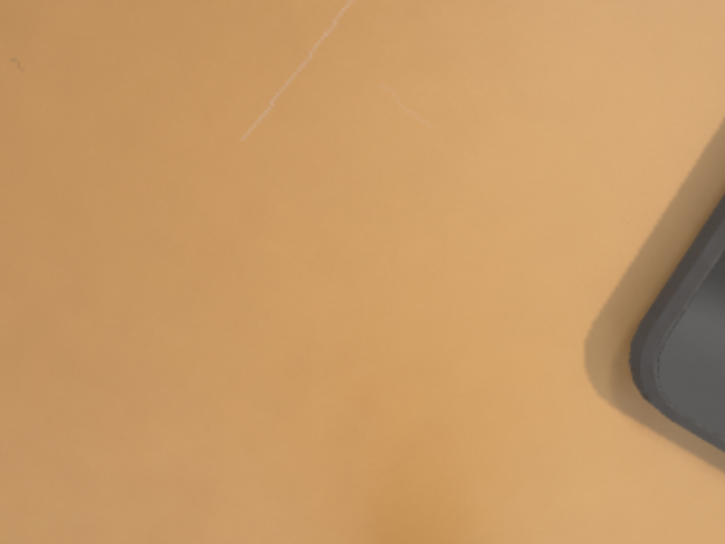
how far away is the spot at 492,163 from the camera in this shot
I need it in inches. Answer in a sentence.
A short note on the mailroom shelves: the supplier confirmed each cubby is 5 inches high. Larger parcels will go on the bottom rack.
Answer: Seen from the camera, the spot at 492,163 lies at a depth of 4.1 inches.
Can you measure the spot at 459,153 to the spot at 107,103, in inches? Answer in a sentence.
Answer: Taking depth into account, the spot at 459,153 and the spot at 107,103 are 2.1 inches apart.
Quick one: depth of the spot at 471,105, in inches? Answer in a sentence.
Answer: Relative to the camera, the spot at 471,105 sits at a depth of 4.1 inches.
